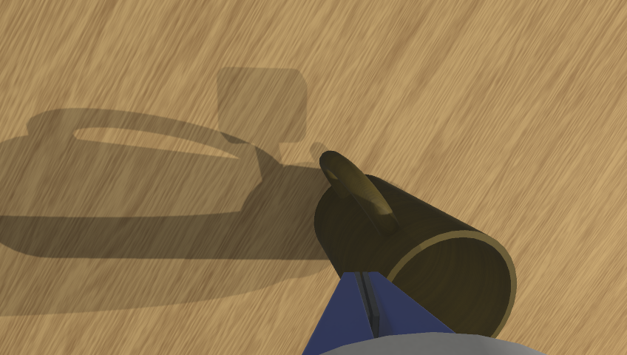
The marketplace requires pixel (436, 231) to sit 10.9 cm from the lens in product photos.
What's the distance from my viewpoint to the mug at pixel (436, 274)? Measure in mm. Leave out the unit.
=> 183
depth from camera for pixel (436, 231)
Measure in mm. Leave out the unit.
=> 123
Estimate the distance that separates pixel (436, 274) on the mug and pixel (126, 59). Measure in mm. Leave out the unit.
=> 217
